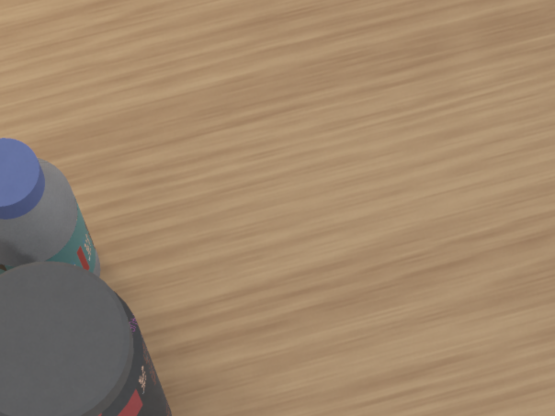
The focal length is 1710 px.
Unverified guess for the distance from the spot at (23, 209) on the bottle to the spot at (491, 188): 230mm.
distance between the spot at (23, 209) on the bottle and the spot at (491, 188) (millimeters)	227
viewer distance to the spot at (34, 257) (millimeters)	711
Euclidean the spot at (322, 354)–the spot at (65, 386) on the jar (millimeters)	171
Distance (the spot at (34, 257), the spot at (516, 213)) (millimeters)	225
